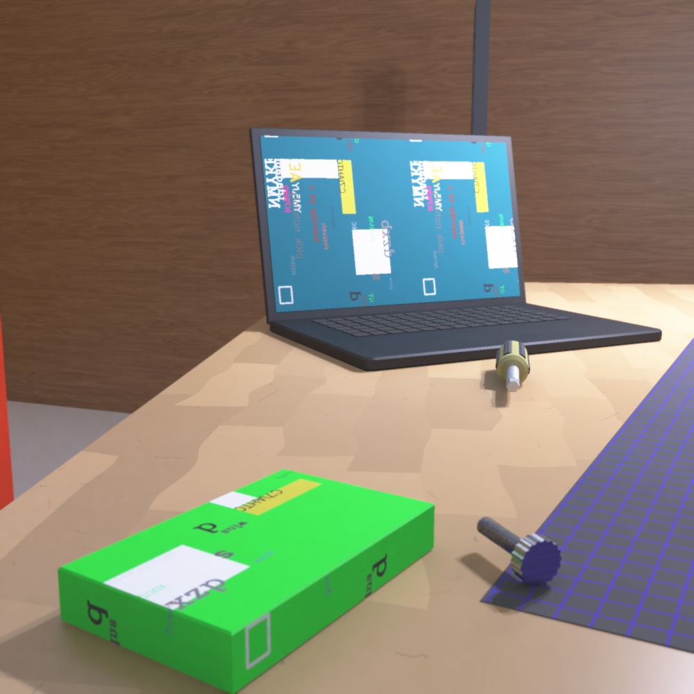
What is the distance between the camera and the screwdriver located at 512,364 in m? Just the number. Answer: 0.66
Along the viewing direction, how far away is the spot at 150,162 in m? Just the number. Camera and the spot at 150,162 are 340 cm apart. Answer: 3.4
